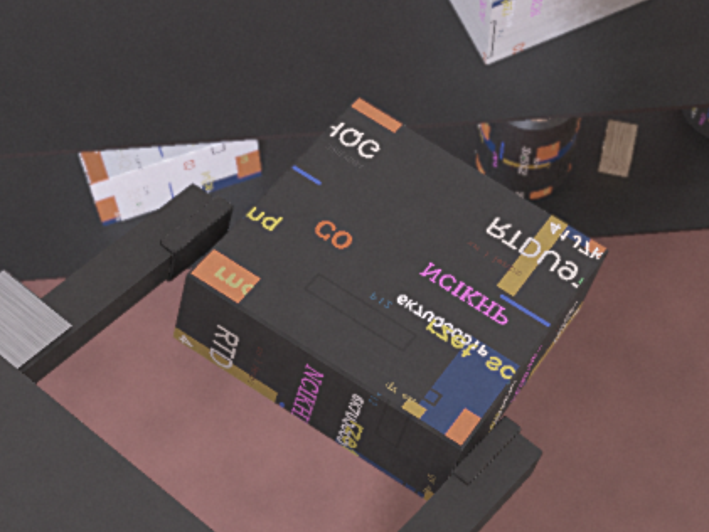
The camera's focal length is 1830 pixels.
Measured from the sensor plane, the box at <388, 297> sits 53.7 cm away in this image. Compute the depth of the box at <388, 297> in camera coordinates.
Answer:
53.7 cm
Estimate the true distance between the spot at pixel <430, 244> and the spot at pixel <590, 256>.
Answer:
approx. 5.1 cm
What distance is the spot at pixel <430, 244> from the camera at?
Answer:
approx. 55.3 cm
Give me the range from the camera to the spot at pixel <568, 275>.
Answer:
approx. 55.7 cm
